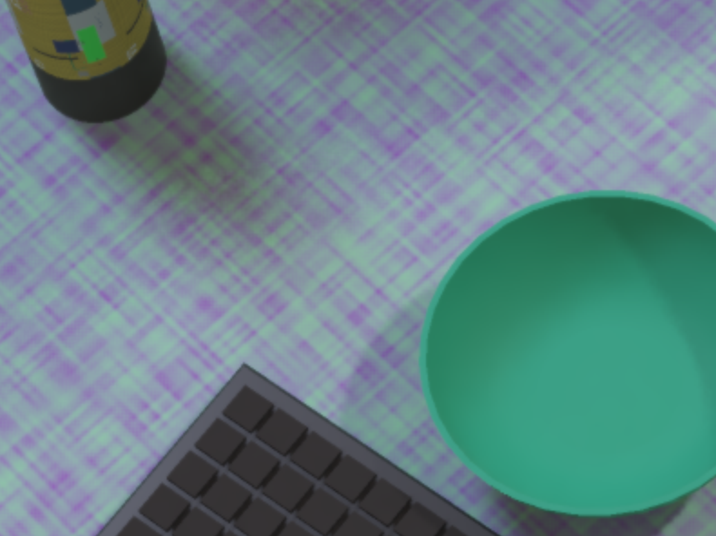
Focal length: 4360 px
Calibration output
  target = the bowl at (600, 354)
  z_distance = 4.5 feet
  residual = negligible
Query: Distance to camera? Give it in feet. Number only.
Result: 4.5
